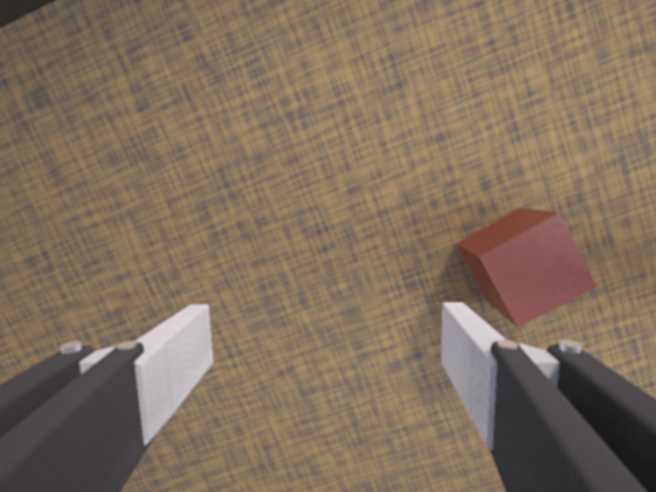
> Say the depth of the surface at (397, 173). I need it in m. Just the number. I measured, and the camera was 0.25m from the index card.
0.273
